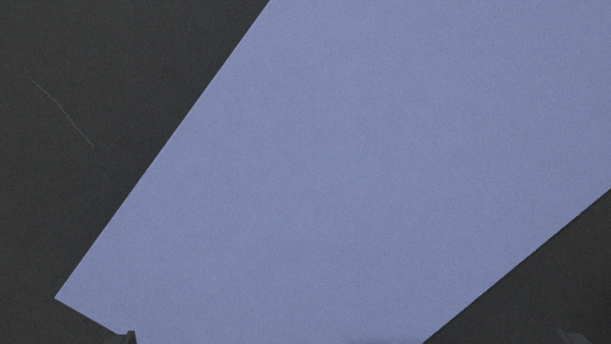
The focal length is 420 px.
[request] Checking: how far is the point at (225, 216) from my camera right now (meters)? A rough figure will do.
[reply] 0.14
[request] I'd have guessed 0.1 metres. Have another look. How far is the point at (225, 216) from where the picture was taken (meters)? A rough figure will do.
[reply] 0.14
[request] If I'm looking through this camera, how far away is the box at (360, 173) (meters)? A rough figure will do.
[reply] 0.14
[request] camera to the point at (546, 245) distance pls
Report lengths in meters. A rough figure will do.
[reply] 0.17
